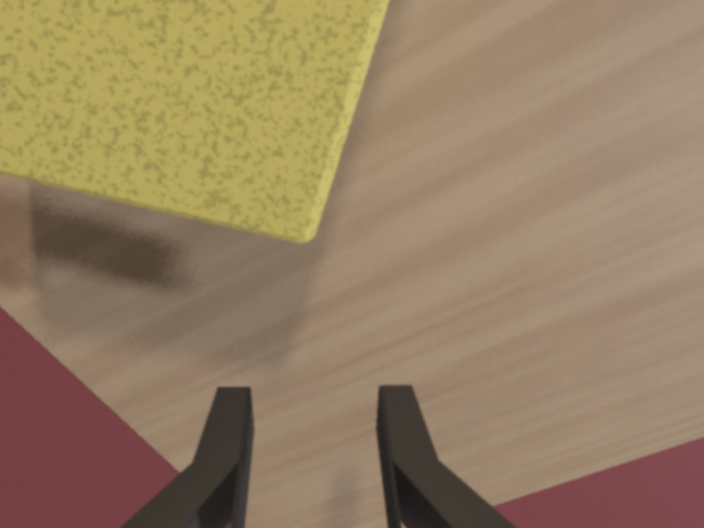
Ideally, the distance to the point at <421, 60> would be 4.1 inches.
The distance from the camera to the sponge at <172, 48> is 3.1 inches.
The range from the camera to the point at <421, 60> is 4.2 inches.
